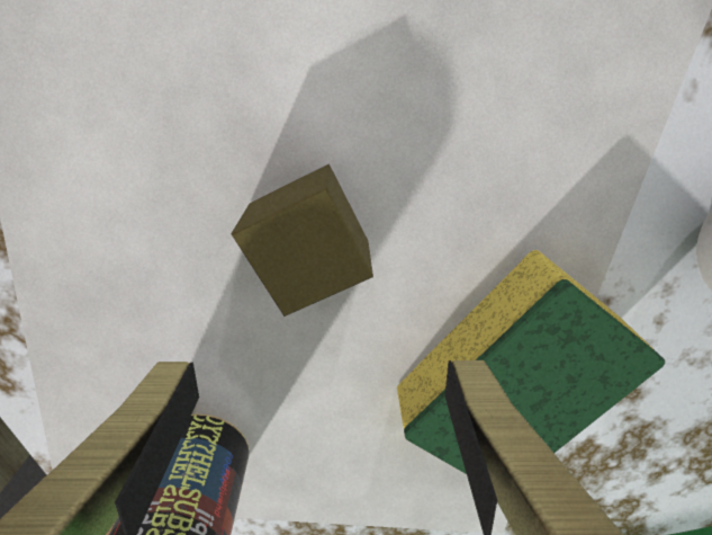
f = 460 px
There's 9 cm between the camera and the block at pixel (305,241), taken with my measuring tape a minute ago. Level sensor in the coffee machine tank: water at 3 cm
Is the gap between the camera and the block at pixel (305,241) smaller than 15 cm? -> Yes.
